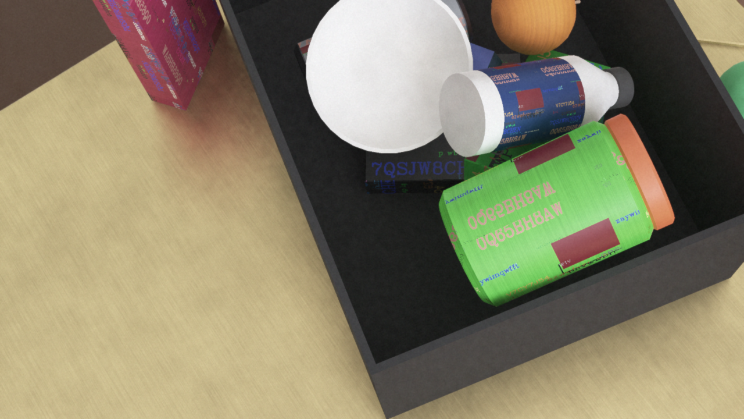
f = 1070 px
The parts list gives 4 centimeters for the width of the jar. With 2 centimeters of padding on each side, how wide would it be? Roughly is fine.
8 centimeters
